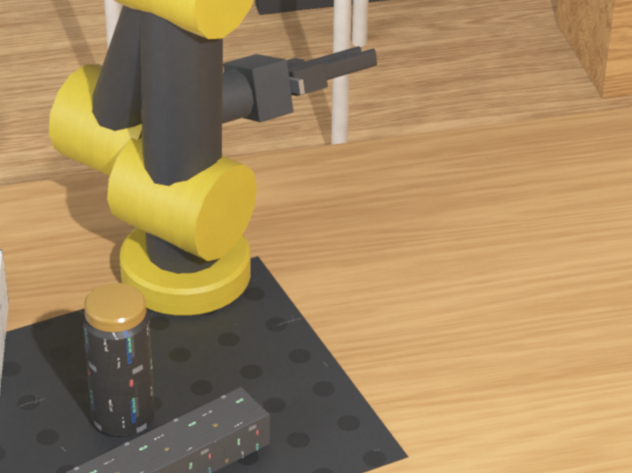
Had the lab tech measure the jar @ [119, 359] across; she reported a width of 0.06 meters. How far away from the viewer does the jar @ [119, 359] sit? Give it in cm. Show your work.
Real size ≈ 6.0 cm (from the question)
Endpoints: (87, 362), (151, 356)
Apparent size = √((151 − 87)² + (362 − 356)²) = 64 px
Focal length ≈ 1930 px
Distance from the camera = focal length × real size / apparent size = 1930 × 6.0 / 64 = 180.9 cm
